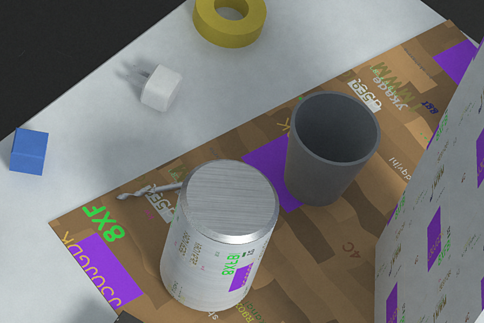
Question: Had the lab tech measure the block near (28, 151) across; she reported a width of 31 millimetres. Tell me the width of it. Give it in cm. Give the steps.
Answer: Physical size ≈ 3.1 cm (from the question)
Answer: 3.1 cm
